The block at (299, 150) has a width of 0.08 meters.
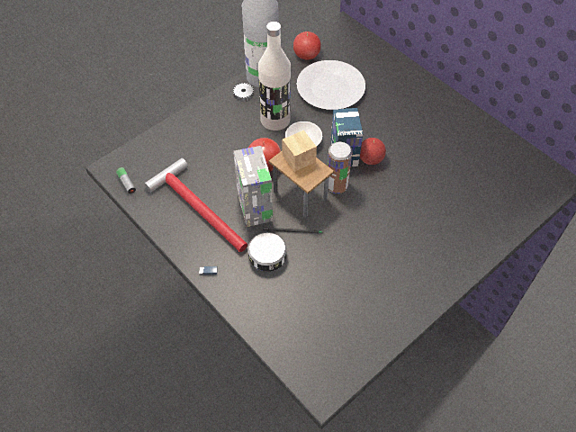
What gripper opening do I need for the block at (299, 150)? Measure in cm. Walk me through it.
Physical size ≈ 8.0 cm (your figure)
So the width is 8.0 cm.
